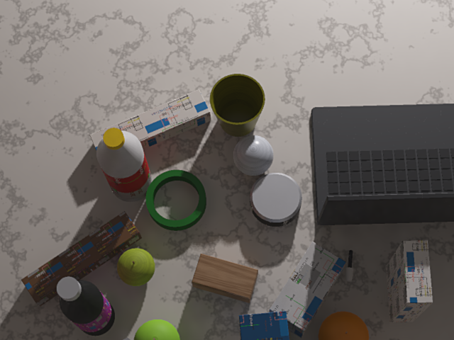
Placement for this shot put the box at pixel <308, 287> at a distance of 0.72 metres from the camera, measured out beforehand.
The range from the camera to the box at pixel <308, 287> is 0.72 metres.
